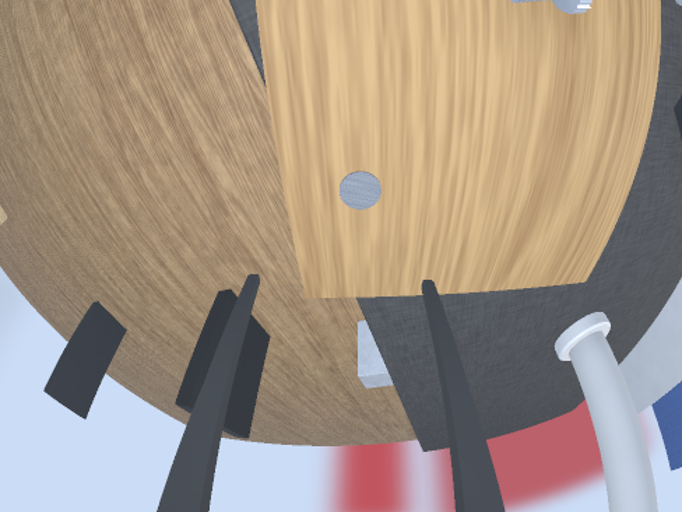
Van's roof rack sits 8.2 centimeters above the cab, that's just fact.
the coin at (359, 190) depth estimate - 16.7 centimeters
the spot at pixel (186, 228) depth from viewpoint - 112.6 centimeters
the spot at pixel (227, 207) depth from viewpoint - 105.3 centimeters
